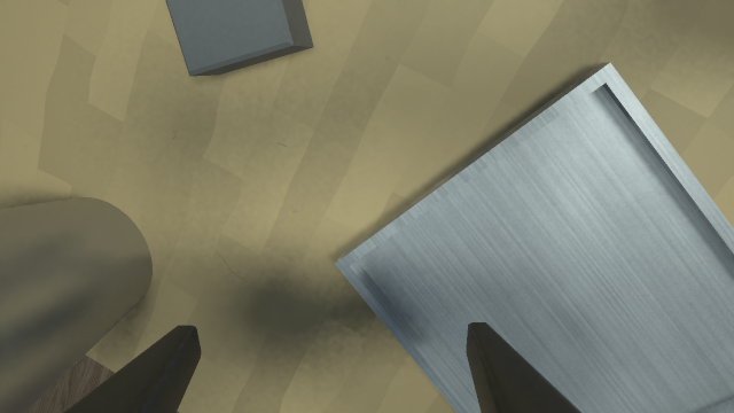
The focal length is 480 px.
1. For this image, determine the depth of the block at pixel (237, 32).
The scene depth at the block at pixel (237, 32) is 145 mm.
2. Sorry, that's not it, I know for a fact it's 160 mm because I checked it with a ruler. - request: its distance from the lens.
Relative to the camera, the block at pixel (237, 32) sits at a depth of 160 mm.
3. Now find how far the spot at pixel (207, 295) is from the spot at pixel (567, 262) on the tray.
From the spot at pixel (567, 262) on the tray to the spot at pixel (207, 295) it is 157 mm.
